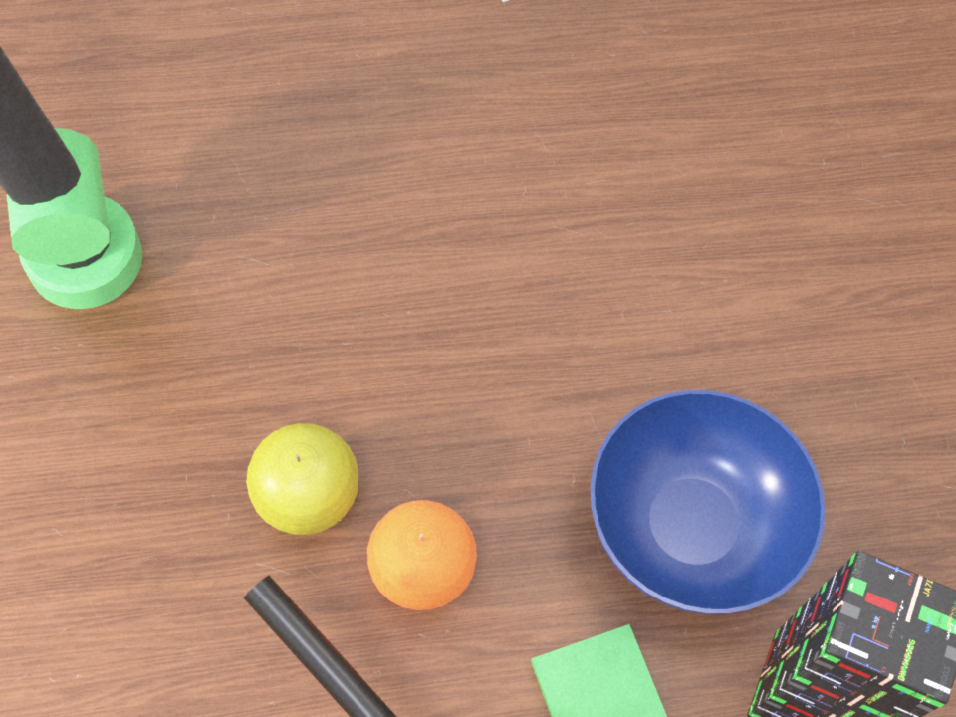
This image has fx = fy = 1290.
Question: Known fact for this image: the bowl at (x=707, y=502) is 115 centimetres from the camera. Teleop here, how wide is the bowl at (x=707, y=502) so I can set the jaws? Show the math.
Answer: Depth ≈ 115.0 cm (given)
Opposite edges: (591, 502), (824, 502)
Apparent span = 824 - 591 = 233 px
Physical span = depth * apparent span / focal length = 115.0 * 233 / 1290 = 20.8 cm
